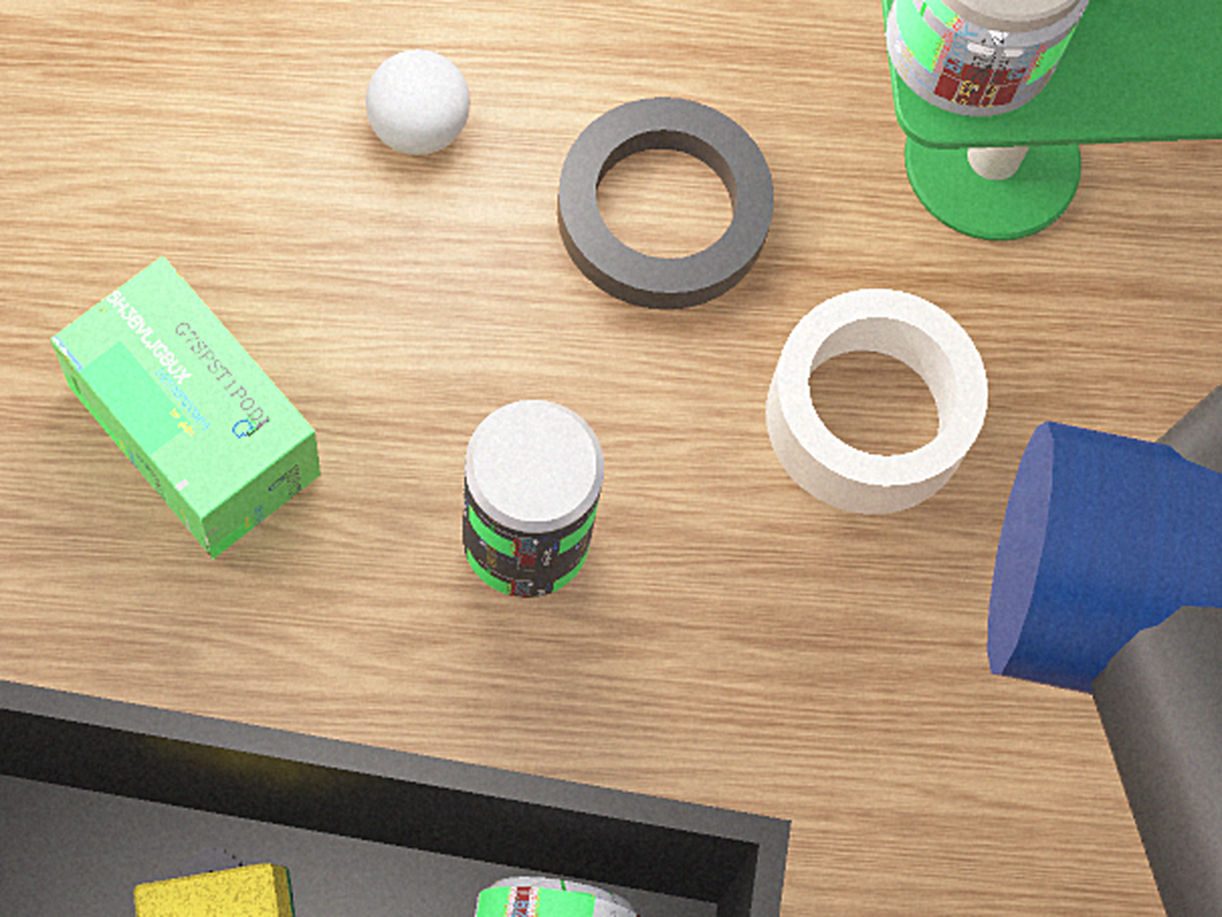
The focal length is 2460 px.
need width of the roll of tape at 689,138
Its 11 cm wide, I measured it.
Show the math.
Real size ≈ 11.0 cm (your figure)
There's nothing to calculate: the width is 11.0 cm.
